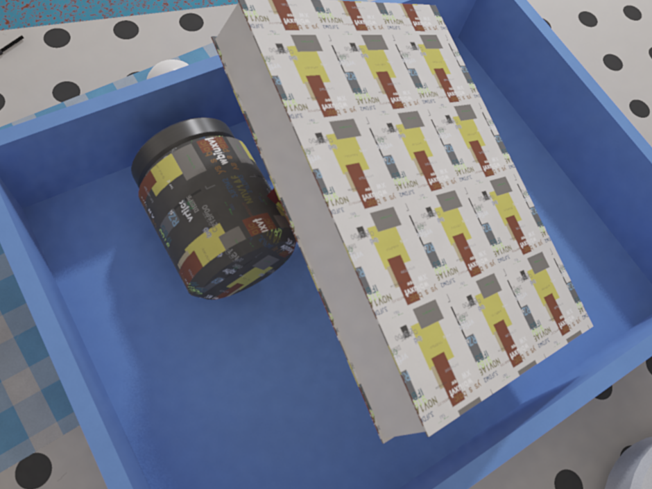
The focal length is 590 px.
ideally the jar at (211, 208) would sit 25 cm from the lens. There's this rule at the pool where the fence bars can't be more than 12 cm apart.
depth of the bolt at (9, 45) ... 45 cm.
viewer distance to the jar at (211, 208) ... 34 cm.
